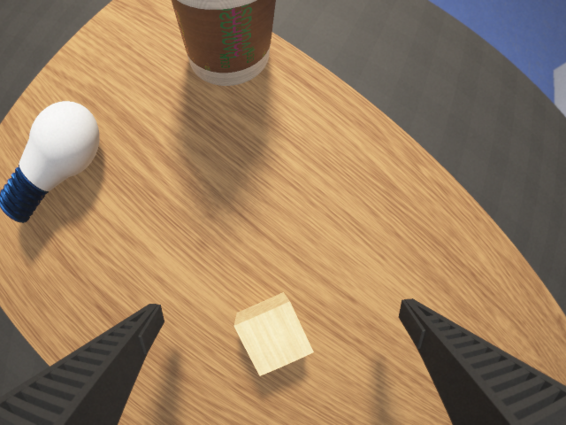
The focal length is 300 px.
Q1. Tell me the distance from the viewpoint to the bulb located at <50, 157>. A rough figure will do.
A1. about 5 inches

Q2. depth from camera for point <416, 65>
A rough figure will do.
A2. about 7 inches

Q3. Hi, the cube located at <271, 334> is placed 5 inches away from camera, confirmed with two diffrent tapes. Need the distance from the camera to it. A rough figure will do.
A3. 5 inches

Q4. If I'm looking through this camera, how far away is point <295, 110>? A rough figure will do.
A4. about 7 inches

